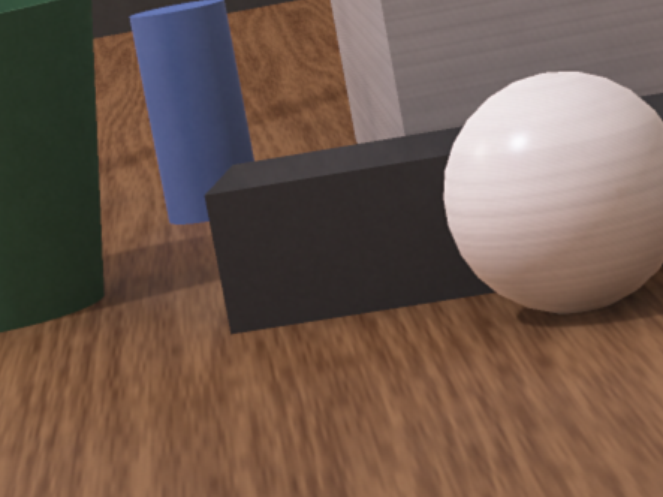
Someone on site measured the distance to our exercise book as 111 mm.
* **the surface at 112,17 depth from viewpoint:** 4305 mm
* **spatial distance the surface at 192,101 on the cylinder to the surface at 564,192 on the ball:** 300 mm
